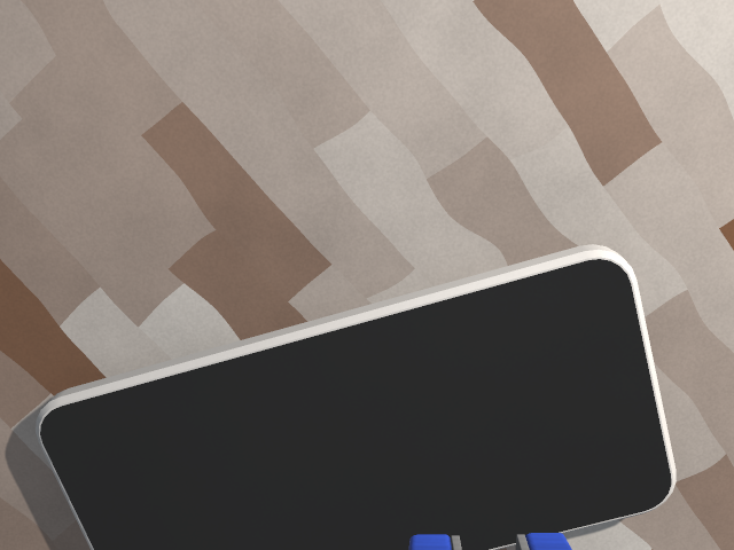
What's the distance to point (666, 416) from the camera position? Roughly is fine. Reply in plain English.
The range from the camera to point (666, 416) is 20cm.
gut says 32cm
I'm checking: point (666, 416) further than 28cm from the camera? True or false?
false
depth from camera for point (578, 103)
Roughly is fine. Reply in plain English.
Point (578, 103) has a depth from the camera of 18cm.
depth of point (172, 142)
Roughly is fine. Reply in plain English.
The z-distance from the camera to point (172, 142) is 18cm.
